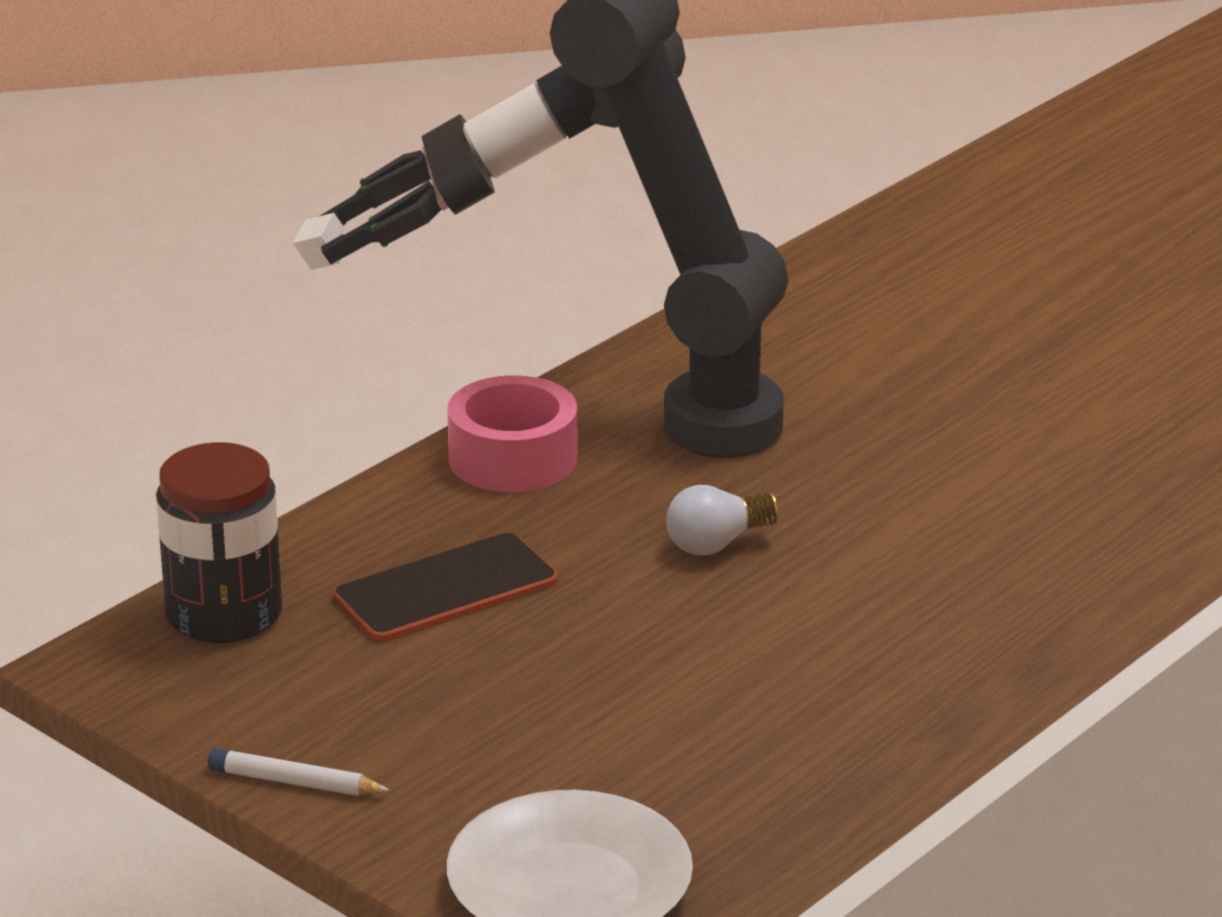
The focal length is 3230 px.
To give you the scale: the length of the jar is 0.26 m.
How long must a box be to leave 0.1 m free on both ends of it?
0.46 m.
